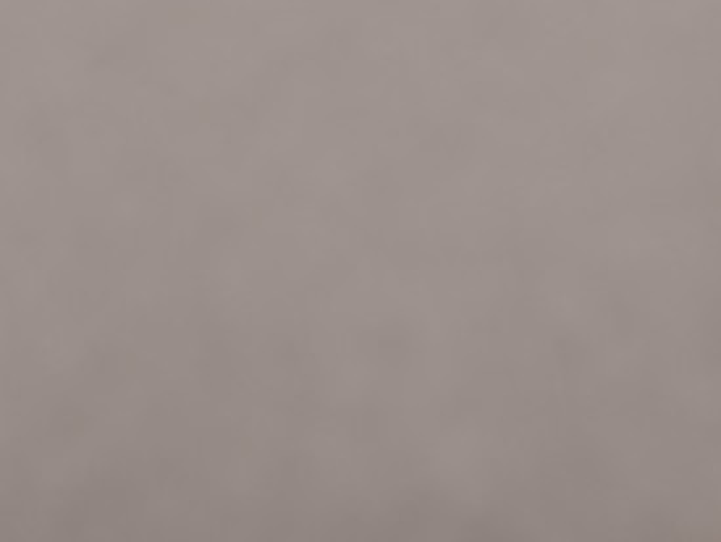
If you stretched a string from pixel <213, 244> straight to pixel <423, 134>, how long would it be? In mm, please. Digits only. 28
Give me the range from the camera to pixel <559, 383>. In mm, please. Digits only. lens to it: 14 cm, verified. 140
